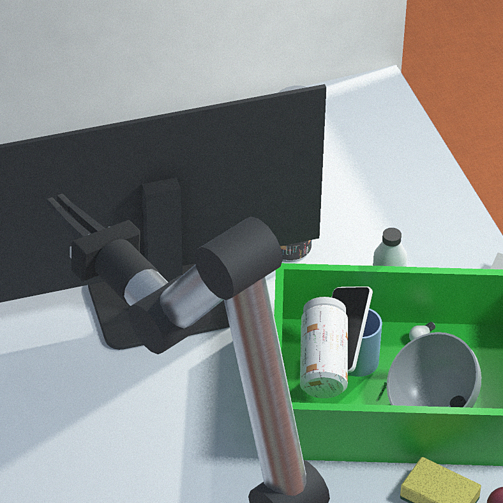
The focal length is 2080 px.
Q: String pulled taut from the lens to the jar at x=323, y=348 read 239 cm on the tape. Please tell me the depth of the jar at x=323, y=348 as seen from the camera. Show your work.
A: Distance ≈ 239.0 cm (from the question)
Answer: 239.0 cm
